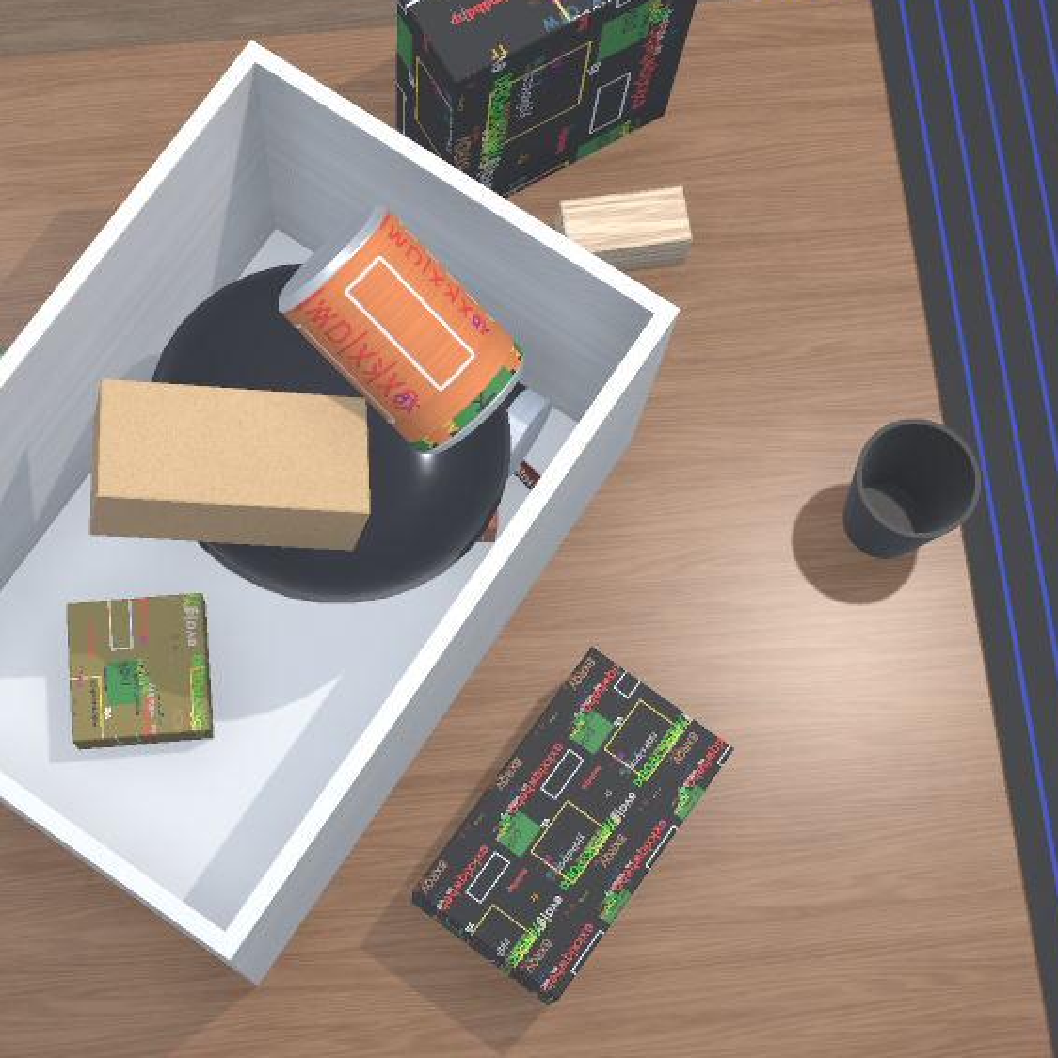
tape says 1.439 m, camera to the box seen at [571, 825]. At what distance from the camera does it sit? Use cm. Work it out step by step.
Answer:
Distance = 143.9 cm (given)
No estimate is needed, so the answer is 143.9 cm.
